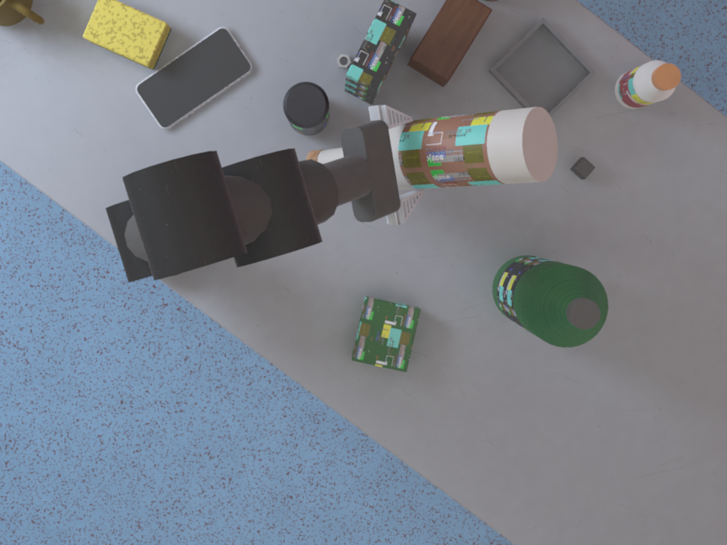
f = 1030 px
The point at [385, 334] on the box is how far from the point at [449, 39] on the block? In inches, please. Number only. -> 14.6
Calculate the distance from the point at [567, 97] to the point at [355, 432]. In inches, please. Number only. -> 36.4
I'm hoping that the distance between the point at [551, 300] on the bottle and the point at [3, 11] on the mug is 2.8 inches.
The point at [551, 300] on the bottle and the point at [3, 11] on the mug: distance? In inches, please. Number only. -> 28.7
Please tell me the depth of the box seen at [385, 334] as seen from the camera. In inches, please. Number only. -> 51.4
